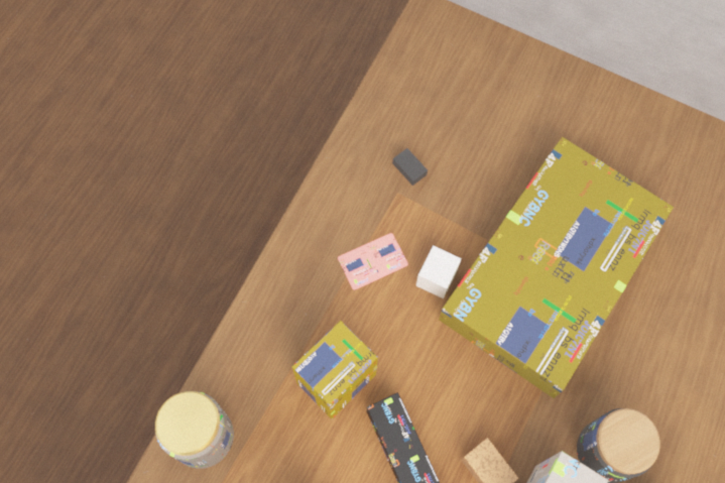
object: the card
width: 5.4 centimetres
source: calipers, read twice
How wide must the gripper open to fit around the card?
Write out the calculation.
True size ≈ 5.4 cm (given)
No estimate is needed, so the answer is 5.4 cm.
